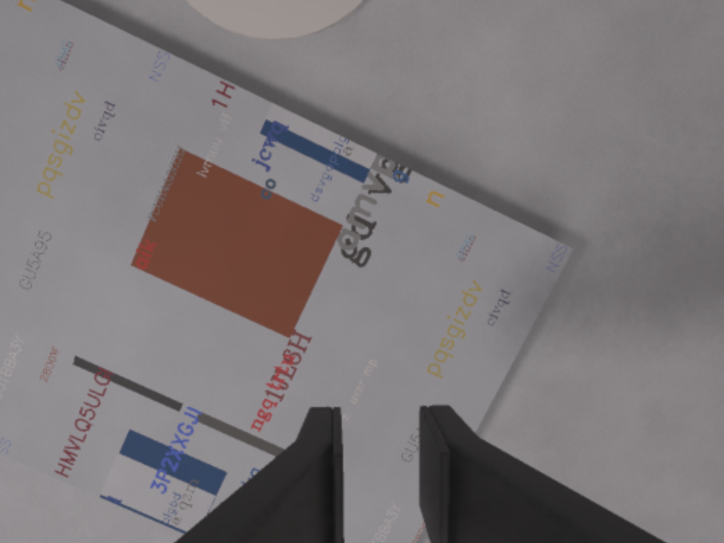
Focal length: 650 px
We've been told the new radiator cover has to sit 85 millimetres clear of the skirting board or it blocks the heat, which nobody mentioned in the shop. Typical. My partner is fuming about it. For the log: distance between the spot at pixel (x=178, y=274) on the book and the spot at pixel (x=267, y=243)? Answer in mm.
34

